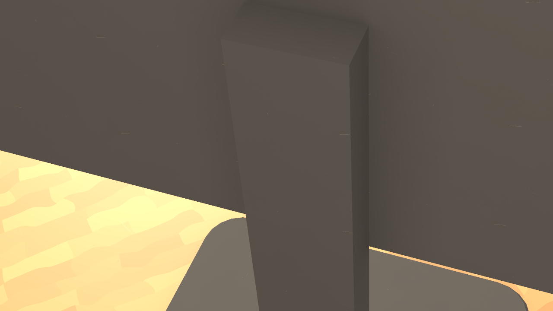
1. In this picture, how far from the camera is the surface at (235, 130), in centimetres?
45.2
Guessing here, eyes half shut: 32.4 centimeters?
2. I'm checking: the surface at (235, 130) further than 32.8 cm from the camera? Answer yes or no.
Yes.
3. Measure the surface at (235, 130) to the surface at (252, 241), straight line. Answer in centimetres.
8
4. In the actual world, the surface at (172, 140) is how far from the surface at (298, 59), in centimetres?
13.4
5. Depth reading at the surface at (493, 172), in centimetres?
44.9
